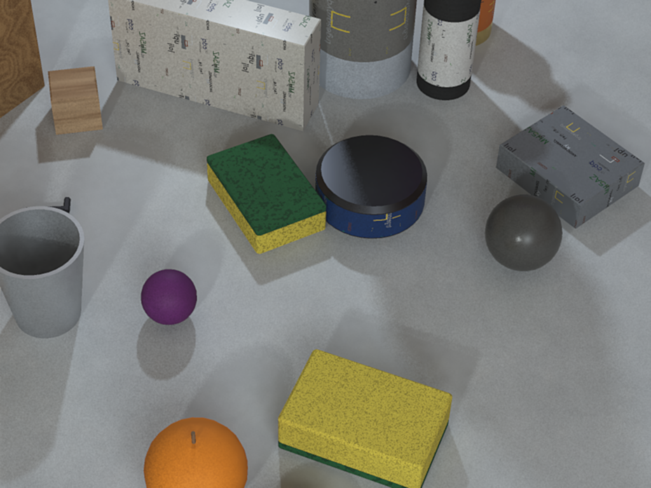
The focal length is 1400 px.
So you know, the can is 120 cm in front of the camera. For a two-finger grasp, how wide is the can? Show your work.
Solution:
Depth = 120.0 cm (your figure)
Edges: (315, 186), (426, 186)
Size in the image = 426 - 315 = 111 px
True size = depth · size in the image / focal length = 120.0 · 111 / 1400 = 9.5 cm
